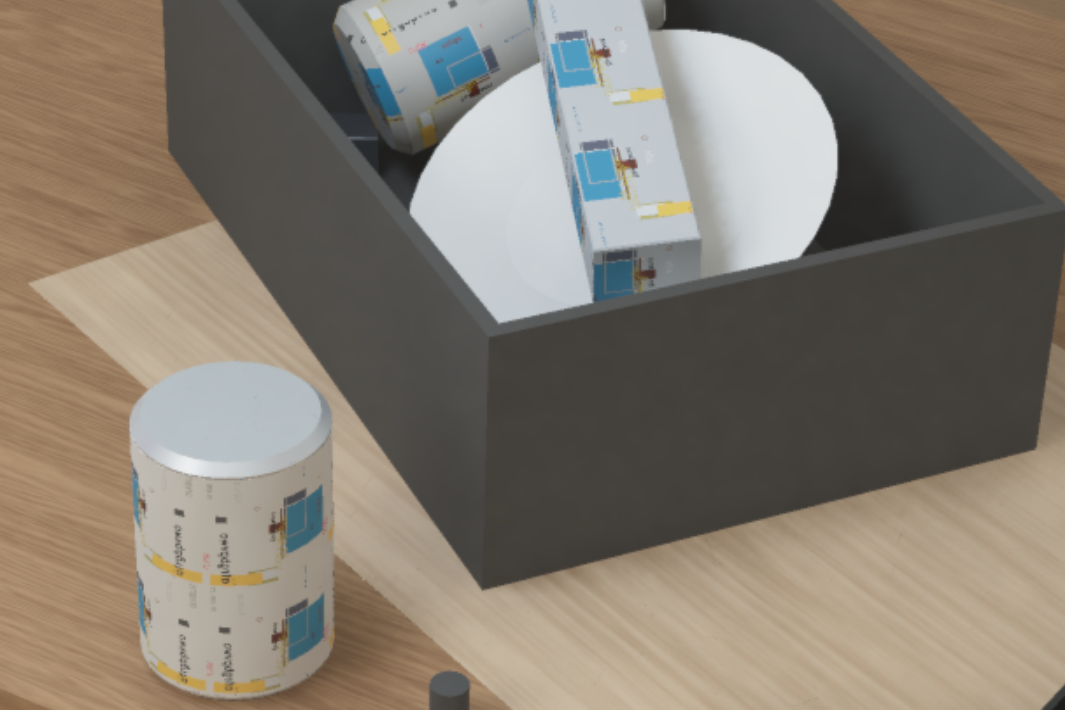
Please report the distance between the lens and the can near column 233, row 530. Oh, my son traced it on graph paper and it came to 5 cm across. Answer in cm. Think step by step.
True span = 5.0 cm (your figure)
Edges: (135, 532), (331, 530)
Span in the image = sqrt((331 - 135)^2 + (532 - 530)^2) = 196 px
Focal length: about 3120 px
Depth = focal length * true span / span in the image = 3120 * 5.0 / 196 = 79.6 cm
